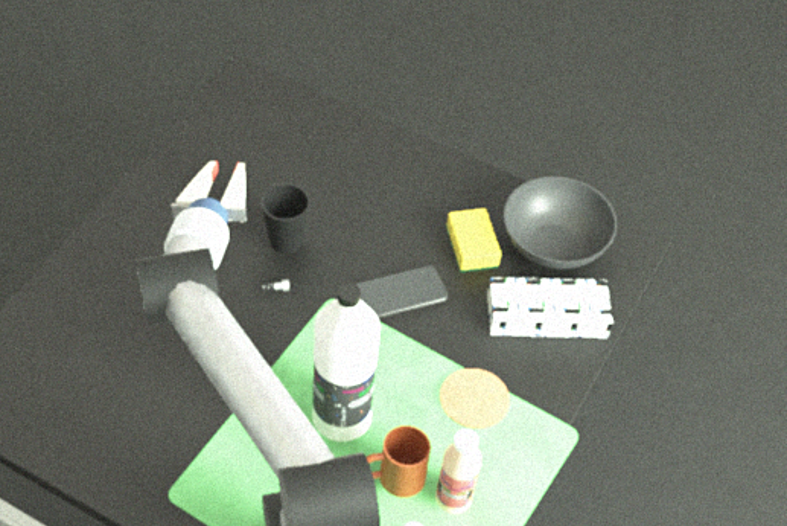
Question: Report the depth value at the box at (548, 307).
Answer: 1.91 m

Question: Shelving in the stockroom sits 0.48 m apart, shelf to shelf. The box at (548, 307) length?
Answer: 0.19 m

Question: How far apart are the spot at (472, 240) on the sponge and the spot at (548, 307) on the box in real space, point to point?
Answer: 0.17 m

